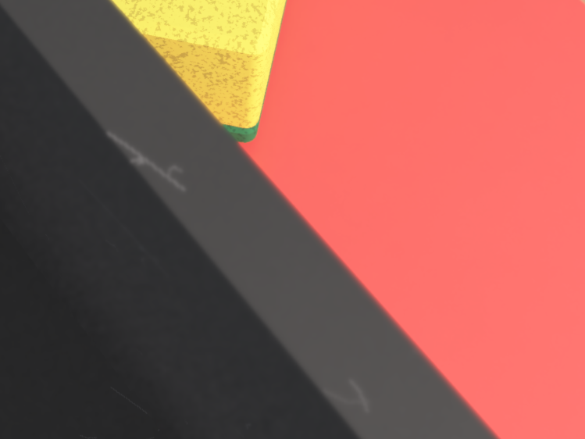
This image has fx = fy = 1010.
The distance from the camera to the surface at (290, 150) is 0.239m.
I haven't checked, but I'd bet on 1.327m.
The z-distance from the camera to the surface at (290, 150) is 0.239m.
